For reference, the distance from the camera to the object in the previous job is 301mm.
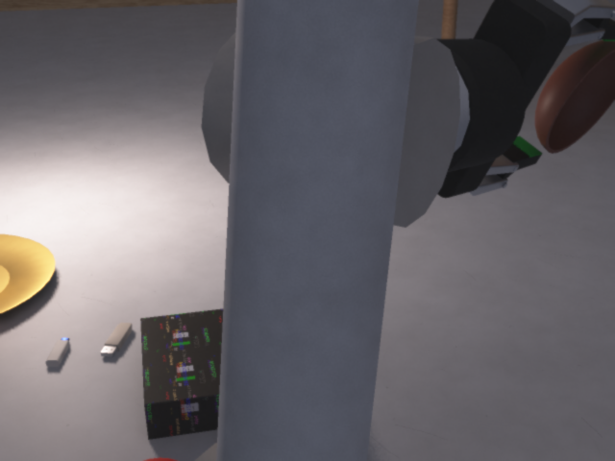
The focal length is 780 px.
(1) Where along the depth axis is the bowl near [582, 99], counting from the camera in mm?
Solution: 597mm.
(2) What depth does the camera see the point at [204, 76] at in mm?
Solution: 1782mm.
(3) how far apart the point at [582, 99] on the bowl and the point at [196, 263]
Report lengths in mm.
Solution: 483mm.
